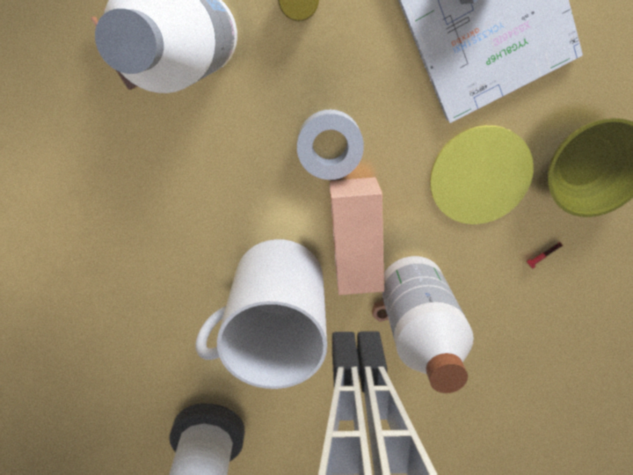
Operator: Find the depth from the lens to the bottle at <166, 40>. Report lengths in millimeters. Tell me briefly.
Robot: 244 mm or so.
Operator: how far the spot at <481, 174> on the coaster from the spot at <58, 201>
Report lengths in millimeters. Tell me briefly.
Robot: 404 mm or so.
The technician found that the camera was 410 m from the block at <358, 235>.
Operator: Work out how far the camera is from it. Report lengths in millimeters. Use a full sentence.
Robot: About 409 mm, going by the photo. Is 410 m a typo?
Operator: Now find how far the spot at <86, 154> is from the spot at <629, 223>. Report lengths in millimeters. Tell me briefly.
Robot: About 531 mm apart.
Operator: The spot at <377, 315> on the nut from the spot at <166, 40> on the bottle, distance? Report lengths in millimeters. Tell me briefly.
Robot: Approximately 345 mm.
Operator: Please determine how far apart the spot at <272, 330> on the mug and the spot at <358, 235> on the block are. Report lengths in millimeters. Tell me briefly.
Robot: 140 mm
